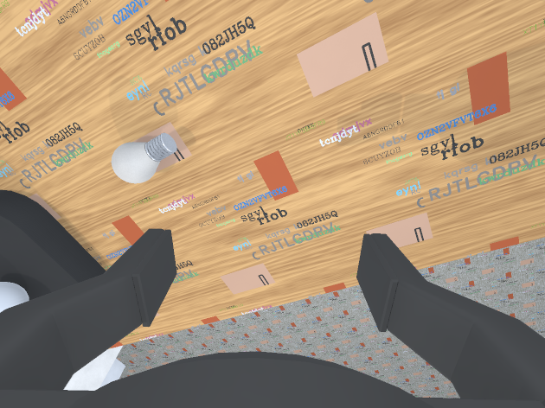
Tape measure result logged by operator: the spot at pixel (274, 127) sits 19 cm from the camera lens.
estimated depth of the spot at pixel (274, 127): 19 cm.
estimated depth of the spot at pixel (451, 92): 17 cm.
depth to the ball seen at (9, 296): 27.2 cm.
